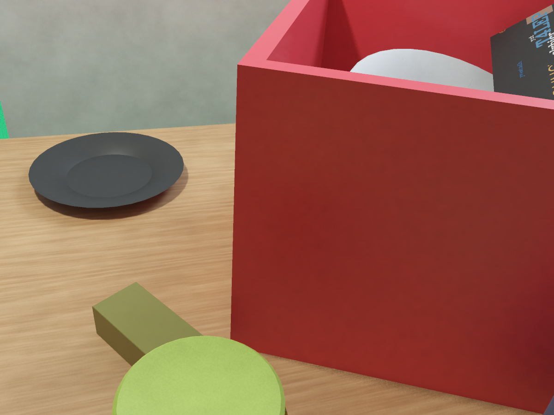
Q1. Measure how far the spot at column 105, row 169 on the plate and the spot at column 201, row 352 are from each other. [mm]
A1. Between the spot at column 105, row 169 on the plate and the spot at column 201, row 352, the distance is 395 mm.

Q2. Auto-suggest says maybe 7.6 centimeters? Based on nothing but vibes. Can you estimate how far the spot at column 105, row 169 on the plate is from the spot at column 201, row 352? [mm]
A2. A string stretched from the spot at column 105, row 169 on the plate to the spot at column 201, row 352 would measure 395 mm.

